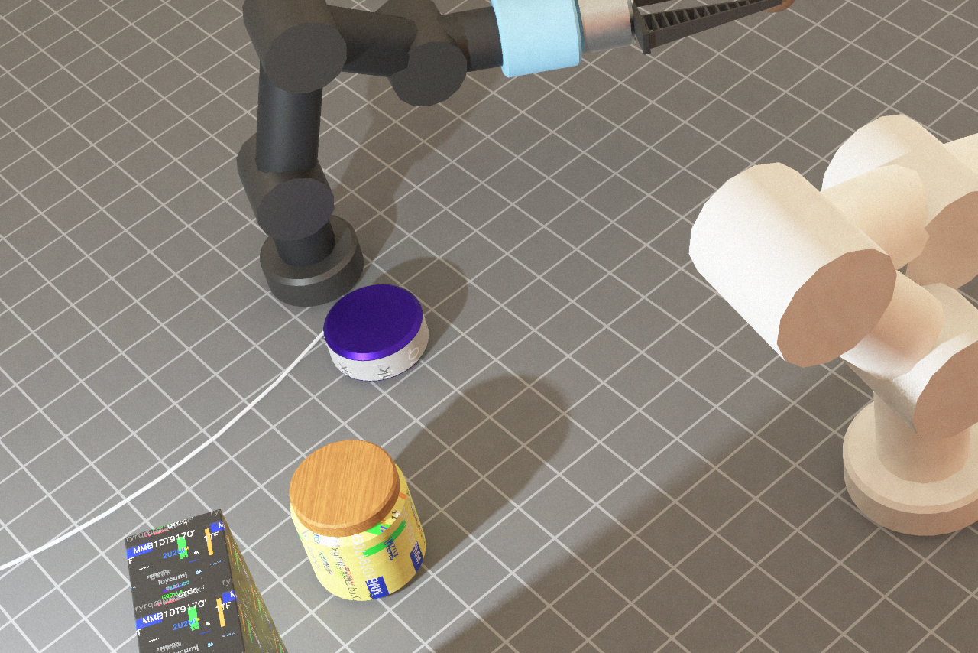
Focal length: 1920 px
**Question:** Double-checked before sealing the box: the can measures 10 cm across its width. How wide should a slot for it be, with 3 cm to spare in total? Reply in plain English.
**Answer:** That comes to 13 cm.

